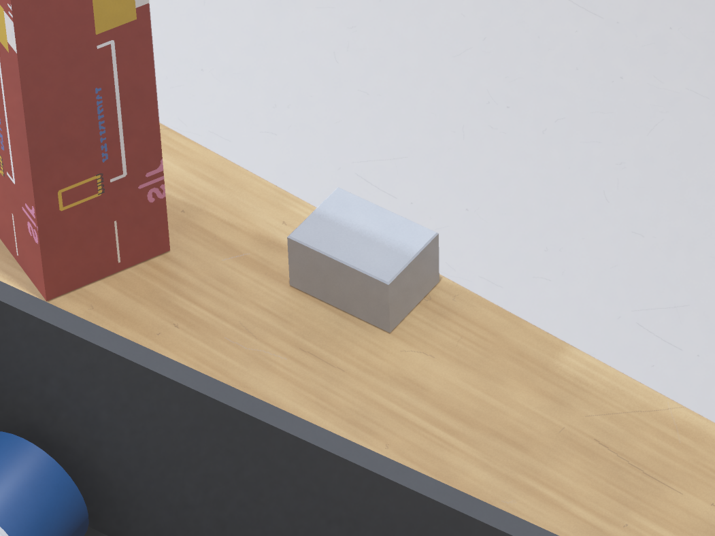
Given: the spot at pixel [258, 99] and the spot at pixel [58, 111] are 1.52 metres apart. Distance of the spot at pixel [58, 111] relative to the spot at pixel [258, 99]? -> It comes to 1.52 metres.
